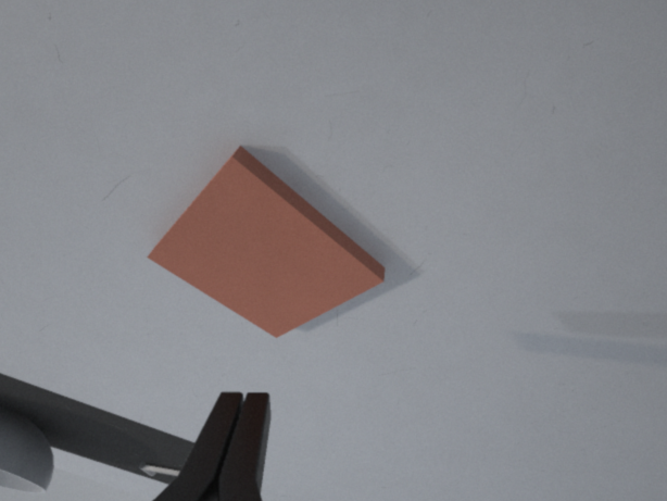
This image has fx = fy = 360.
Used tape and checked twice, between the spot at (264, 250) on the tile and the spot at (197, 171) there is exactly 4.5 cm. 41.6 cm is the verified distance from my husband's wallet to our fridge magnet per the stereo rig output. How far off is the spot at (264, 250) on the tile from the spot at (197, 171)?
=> I get 4.5 cm.
